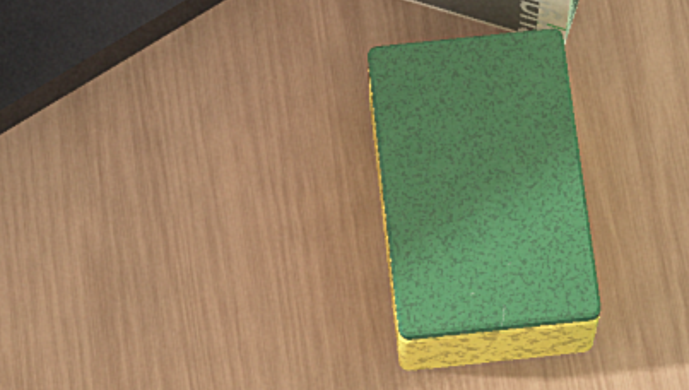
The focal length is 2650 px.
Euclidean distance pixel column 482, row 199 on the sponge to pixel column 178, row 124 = 0.11 metres
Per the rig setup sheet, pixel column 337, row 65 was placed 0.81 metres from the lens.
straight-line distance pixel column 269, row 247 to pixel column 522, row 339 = 0.08 metres
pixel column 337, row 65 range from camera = 0.81 metres
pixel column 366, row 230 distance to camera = 0.79 metres
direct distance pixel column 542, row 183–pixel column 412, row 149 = 0.04 metres
